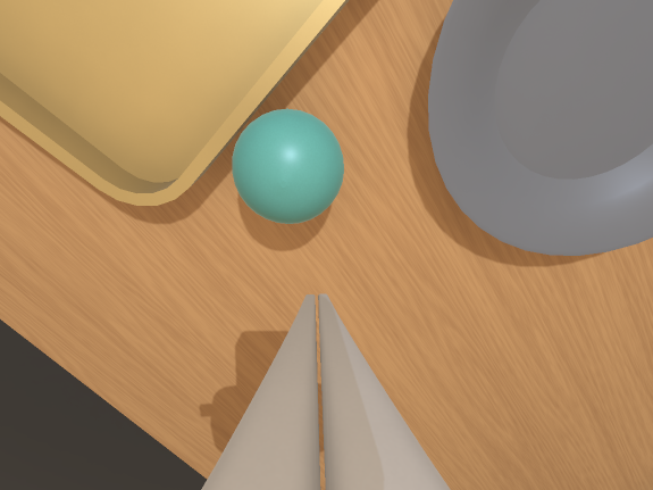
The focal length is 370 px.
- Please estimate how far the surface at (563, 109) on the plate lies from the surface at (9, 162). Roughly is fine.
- 0.31 m
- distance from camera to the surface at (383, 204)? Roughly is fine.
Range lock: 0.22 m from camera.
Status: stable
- 0.22 m
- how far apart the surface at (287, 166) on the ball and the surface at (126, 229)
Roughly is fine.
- 0.13 m
